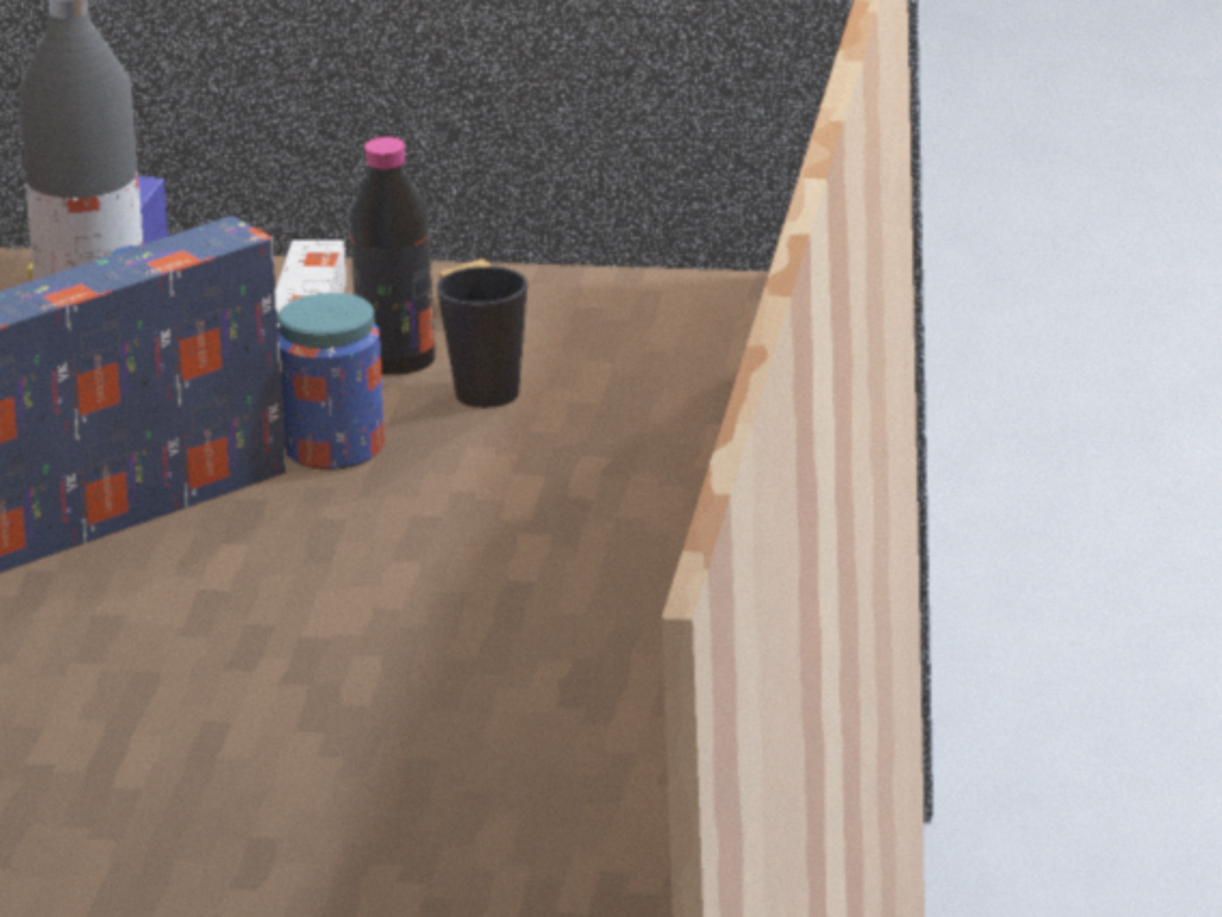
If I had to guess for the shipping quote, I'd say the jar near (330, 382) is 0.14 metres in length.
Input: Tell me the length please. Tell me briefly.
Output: My estimate is 0.13 metres.
